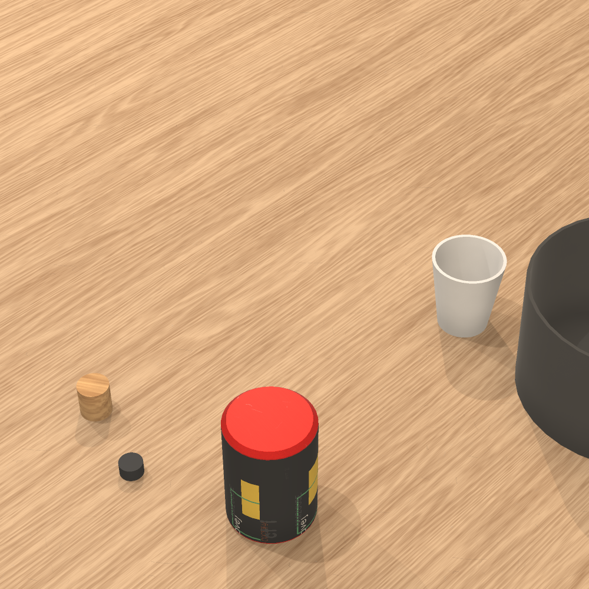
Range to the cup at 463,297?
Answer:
~1181 mm
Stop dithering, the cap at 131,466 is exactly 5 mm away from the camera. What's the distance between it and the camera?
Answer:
About 1095 mm, going by the photo. Is 5 mm a typo?
